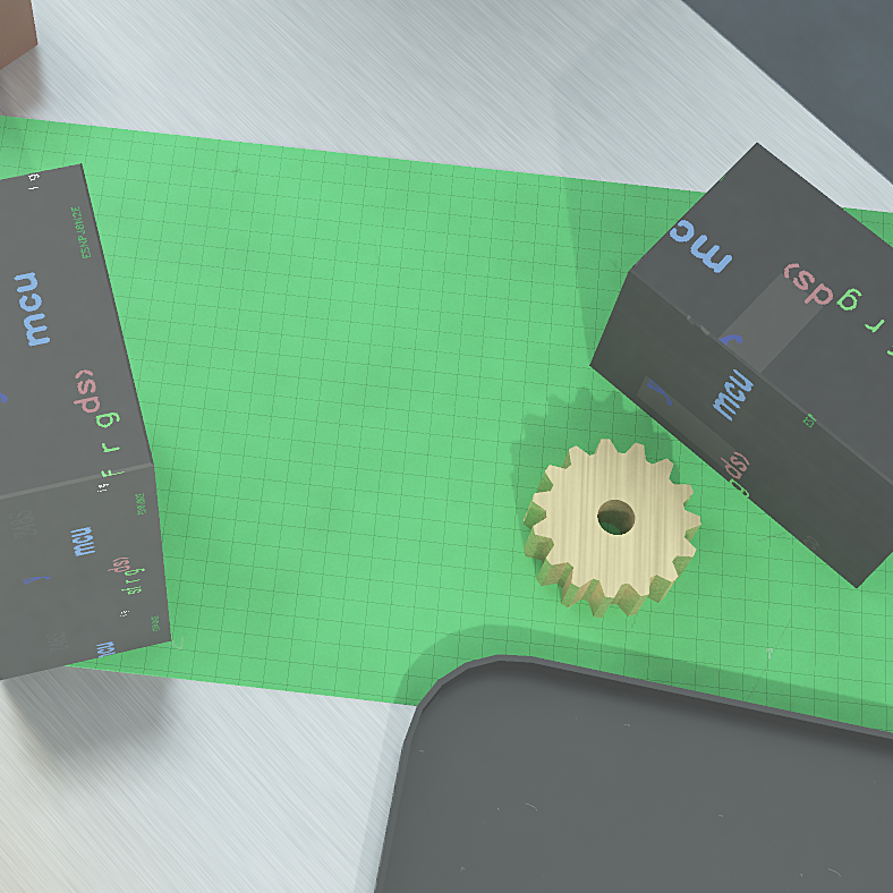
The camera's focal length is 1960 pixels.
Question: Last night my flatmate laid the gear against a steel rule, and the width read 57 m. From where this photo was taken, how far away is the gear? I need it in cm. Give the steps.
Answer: 57 m can't be right, so I'll go by the picture.
Physical size ≈ 5.7 cm
Edges: (538, 488), (682, 570)
Apparent size = sqrt((682 - 538)^2 + (570 - 488)^2) = 166 px
Depth = focal length * physical size / apparent size = 1960 * 5.7 / 166 = 67.3 cm
